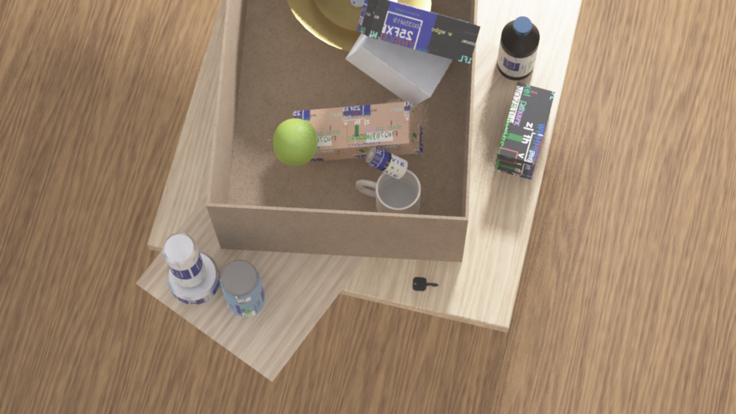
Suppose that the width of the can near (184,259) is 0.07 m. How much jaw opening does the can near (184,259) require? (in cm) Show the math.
Actual span: about 7.0 cm, as given
So the width is 7.0 cm.
